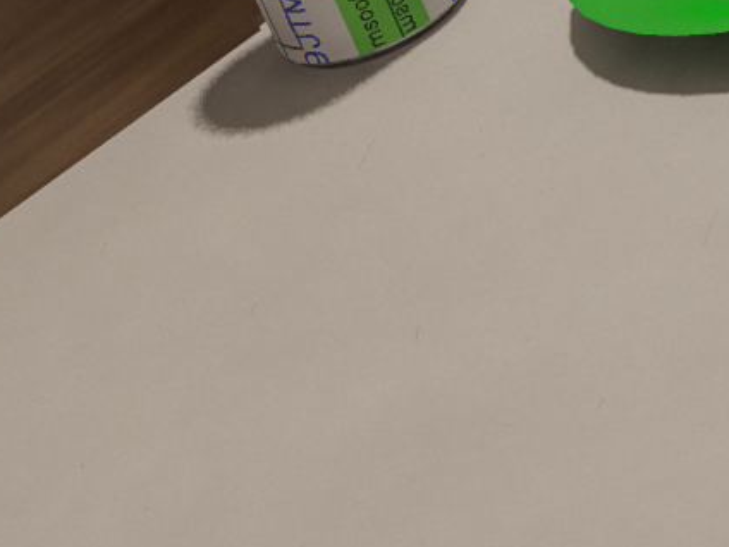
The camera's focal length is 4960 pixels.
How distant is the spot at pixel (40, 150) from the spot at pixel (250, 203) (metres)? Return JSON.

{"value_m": 0.11}

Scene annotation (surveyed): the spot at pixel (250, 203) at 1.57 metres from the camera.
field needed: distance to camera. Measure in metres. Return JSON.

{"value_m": 1.57}

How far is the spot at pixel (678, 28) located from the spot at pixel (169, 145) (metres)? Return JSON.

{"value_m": 0.2}

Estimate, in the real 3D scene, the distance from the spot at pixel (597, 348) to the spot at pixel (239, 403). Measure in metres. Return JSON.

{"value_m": 0.12}

